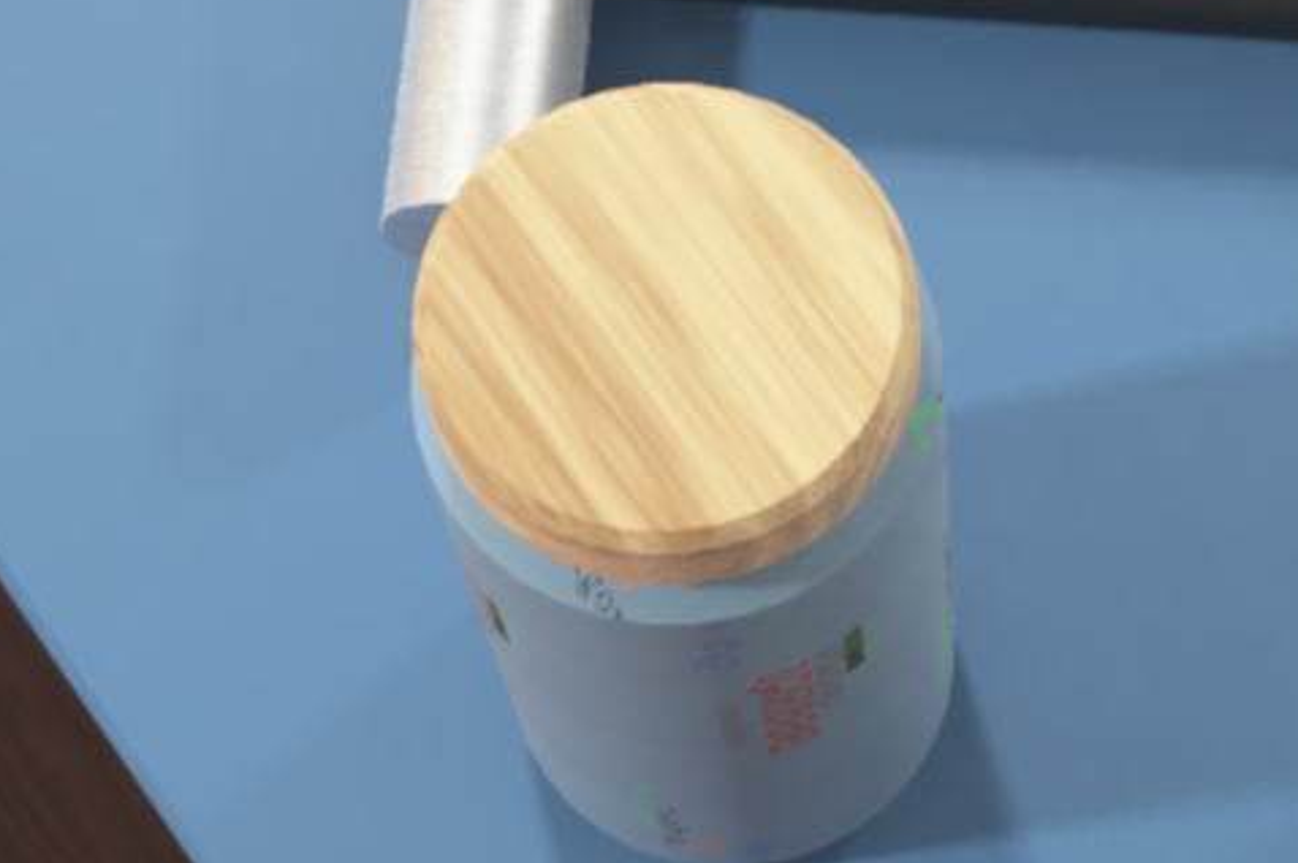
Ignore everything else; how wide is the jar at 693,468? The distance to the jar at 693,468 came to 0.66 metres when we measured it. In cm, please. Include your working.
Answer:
Depth = 66.0 cm, as given
Edges: (463, 559), (944, 387)
Size in pixels = √((944 − 463)² + (559 − 387)²) = 511 px
Focal length ≈ 4340 px
Physical size = depth × size in pixels / focal length = 66.0 × 511 / 4340 = 7.8 cm
